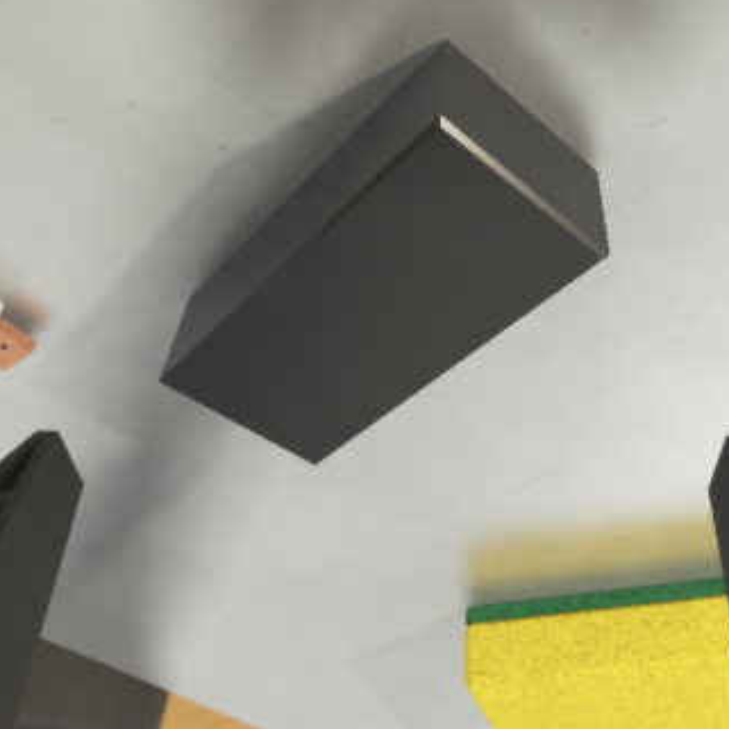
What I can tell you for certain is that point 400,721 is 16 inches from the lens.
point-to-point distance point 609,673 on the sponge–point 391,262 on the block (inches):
7.4
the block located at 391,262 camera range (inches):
6.7
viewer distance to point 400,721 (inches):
16
